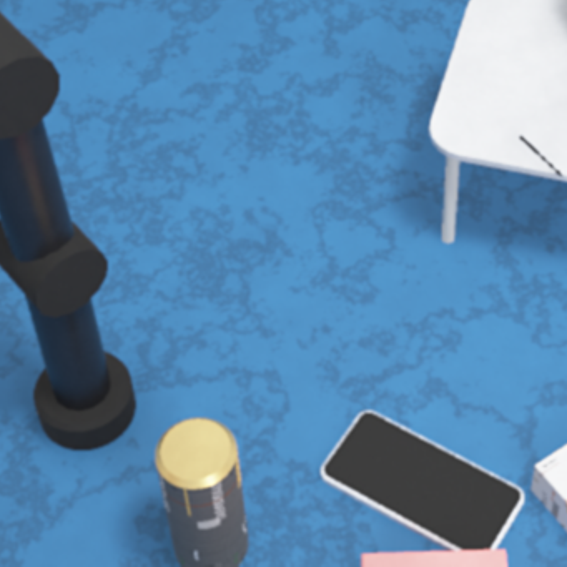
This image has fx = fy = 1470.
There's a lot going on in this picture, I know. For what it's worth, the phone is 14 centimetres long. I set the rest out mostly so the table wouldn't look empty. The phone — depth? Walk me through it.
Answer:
True size = 14.0 cm (given)
Opposite edges: (340, 443), (506, 530)
Size in pixels = √((506 - 340)² + (530 - 443)²) = 187 px
Depth = focal length × true size / size in pixels = 1470 × 14.0 / 187 = 110.1 cm
